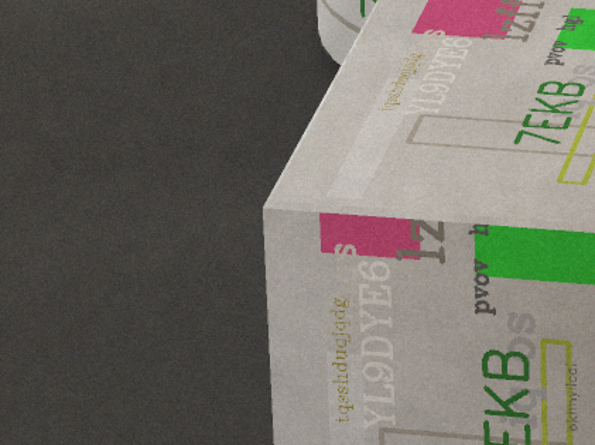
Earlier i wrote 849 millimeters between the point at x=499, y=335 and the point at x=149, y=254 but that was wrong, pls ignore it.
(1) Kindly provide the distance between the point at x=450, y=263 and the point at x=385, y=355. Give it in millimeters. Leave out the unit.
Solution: 17
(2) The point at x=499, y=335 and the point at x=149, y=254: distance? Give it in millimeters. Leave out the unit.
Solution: 156
